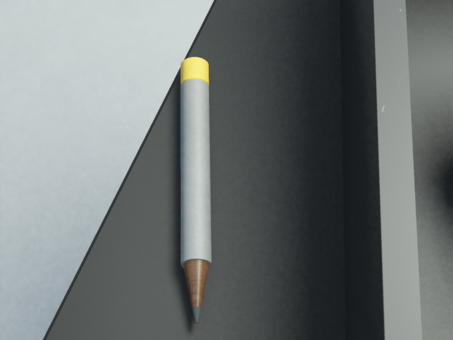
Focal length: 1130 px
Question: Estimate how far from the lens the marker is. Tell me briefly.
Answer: About 22.2 in.

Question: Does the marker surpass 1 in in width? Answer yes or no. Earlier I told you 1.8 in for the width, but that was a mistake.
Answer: No.

